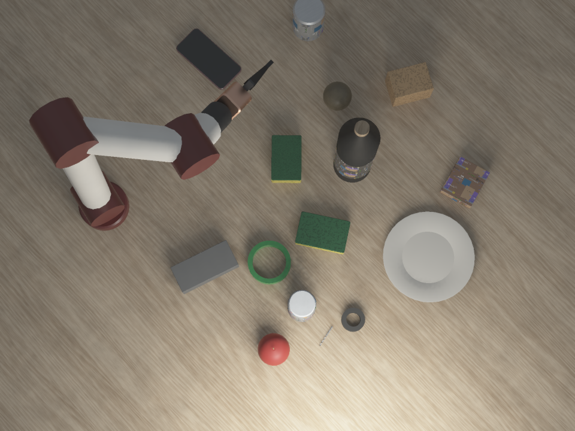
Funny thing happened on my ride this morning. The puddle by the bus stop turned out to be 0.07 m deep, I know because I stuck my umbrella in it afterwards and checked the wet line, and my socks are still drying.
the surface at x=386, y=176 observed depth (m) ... 2.29
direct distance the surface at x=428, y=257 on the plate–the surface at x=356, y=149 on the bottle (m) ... 0.36
